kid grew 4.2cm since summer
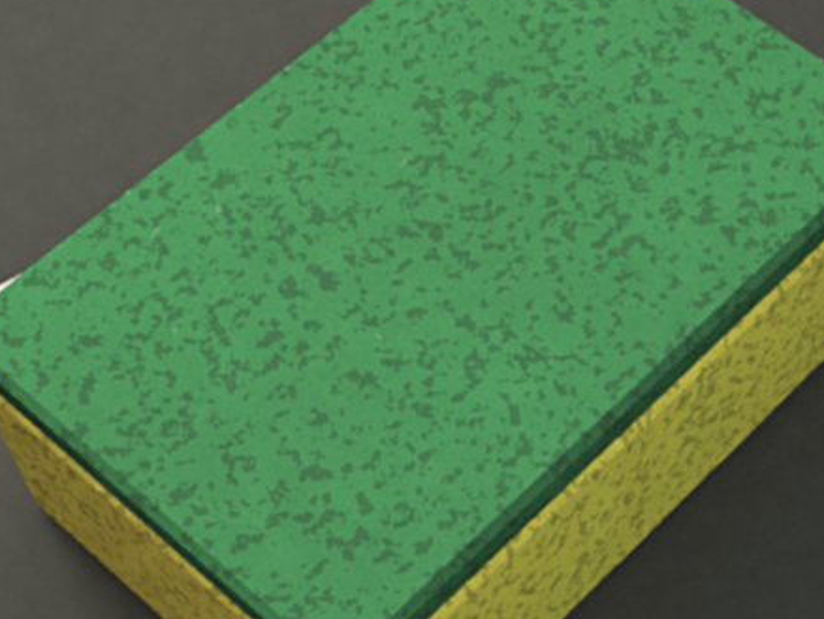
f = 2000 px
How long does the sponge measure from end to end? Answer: 9.7cm.
